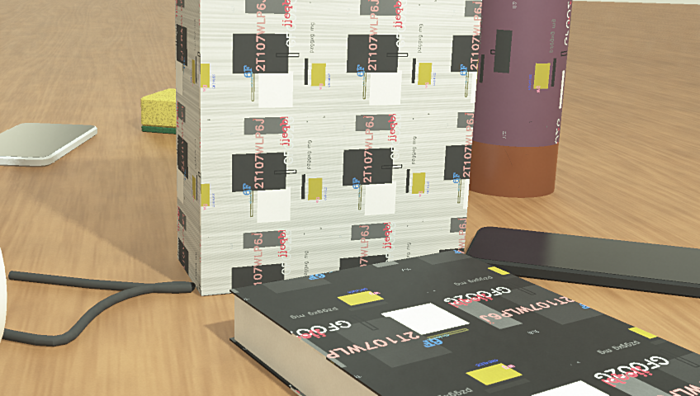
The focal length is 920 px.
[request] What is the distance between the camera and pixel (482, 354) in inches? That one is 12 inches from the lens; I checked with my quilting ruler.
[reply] 12 inches.
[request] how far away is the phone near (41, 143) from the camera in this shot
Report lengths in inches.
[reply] 26.9 inches.
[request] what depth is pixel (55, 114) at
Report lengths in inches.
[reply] 33.3 inches.
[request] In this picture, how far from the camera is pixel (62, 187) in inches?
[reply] 23 inches.
